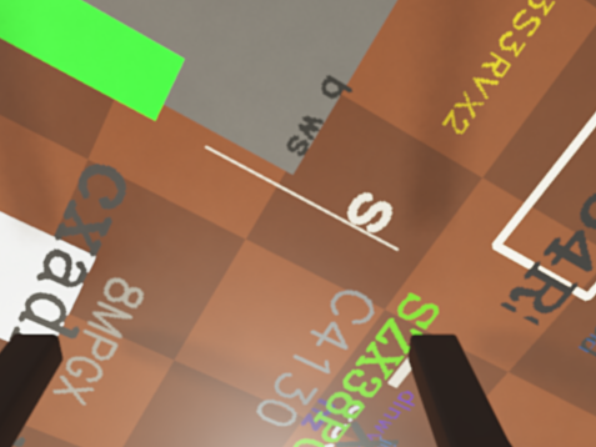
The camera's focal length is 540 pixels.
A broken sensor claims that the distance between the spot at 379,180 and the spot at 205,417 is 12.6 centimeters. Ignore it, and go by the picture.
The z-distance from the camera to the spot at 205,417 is 13.7 centimeters.
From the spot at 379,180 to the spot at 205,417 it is 7.5 centimeters.
